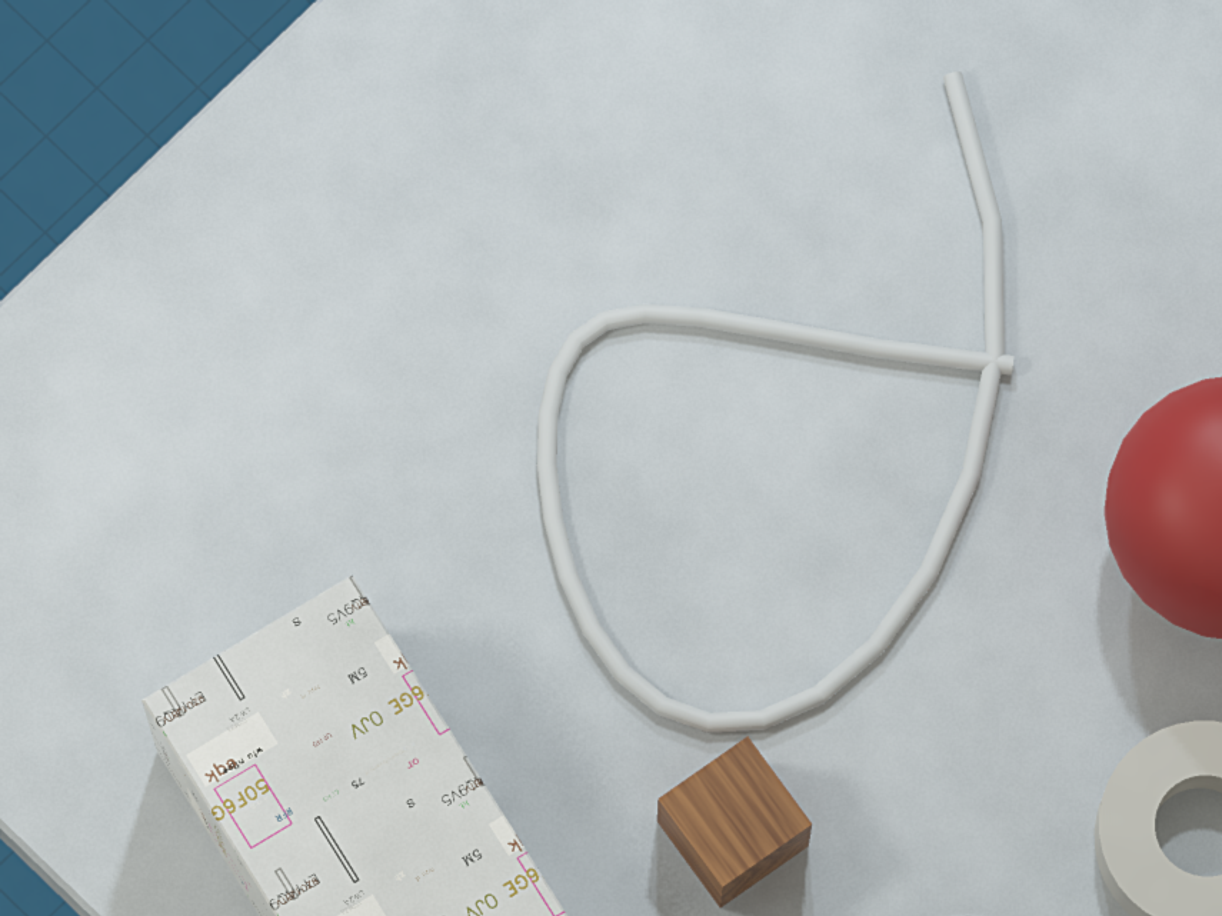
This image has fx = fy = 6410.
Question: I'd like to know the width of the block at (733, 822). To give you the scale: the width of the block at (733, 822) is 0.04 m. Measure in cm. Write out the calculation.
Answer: Physical size = 4.0 cm (your figure)
There's nothing to calculate: the width is 4.0 cm.
